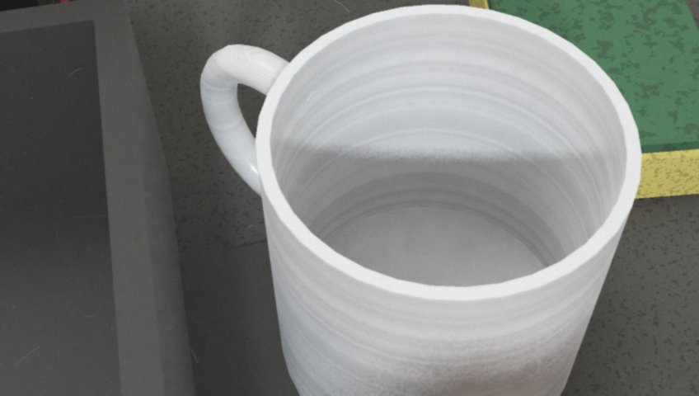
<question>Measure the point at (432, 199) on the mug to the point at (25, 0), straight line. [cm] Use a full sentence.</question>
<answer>In the real scene, the point at (432, 199) on the mug and the point at (25, 0) are separated by 13.4 cm, point to point.</answer>
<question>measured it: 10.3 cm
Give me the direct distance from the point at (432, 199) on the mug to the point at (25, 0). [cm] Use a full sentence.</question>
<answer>In the real scene, the point at (432, 199) on the mug and the point at (25, 0) are separated by 10.3 cm, point to point.</answer>
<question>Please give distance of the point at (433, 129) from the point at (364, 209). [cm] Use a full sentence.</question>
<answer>As the crow flies, the point at (433, 129) to the point at (364, 209) is 2.9 cm.</answer>
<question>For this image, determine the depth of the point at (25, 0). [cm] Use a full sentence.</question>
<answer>Along the camera's viewing axis, the point at (25, 0) is 22 cm out.</answer>
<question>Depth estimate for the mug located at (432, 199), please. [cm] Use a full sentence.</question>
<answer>In camera coordinates, the mug located at (432, 199) has a depth of 23.1 cm.</answer>
